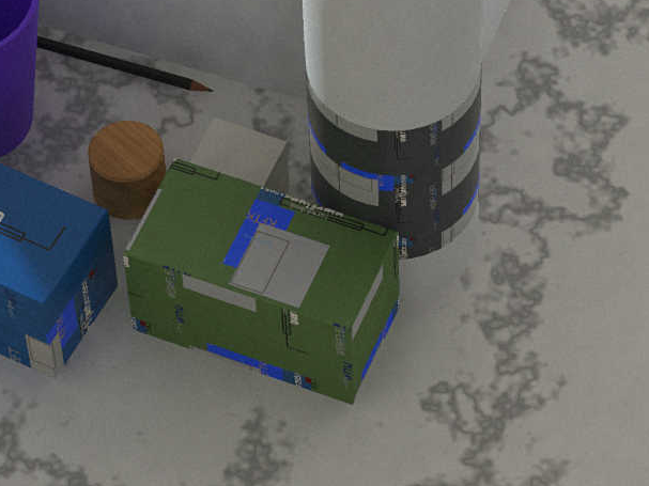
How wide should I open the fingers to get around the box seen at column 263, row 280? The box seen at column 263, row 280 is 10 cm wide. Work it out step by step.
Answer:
True size = 10.0 cm (given)
No estimate is needed, so the answer is 10.0 cm.
